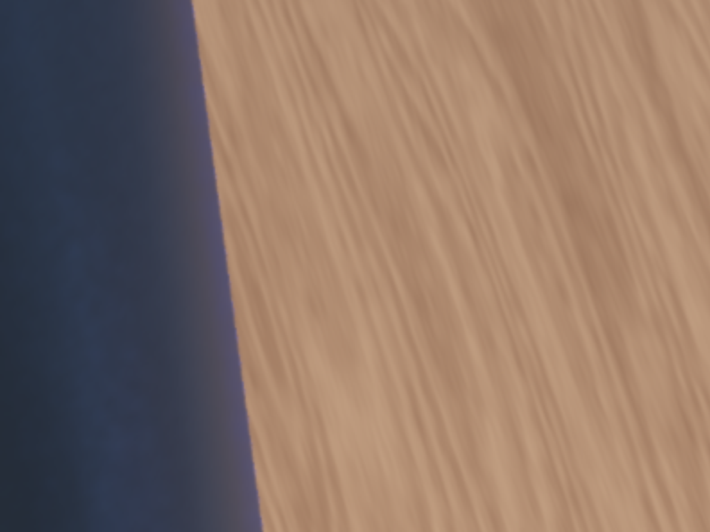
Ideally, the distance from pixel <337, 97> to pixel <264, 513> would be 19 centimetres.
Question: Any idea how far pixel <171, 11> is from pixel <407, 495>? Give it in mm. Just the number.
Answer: 561

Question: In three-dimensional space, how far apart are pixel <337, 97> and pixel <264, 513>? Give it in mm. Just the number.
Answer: 104

